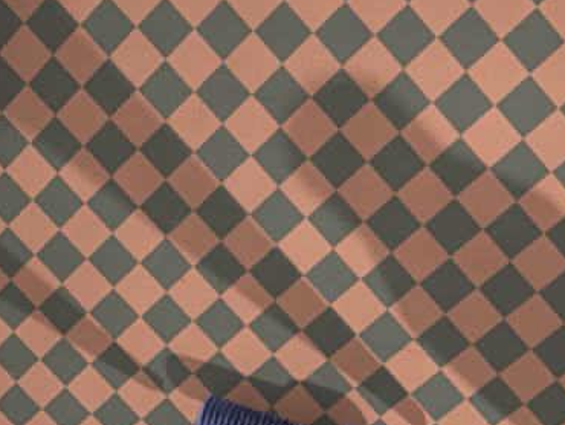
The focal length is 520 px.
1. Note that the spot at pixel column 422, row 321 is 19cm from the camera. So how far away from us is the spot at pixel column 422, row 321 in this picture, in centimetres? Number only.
19
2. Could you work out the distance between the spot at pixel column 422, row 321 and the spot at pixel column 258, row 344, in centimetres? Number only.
7
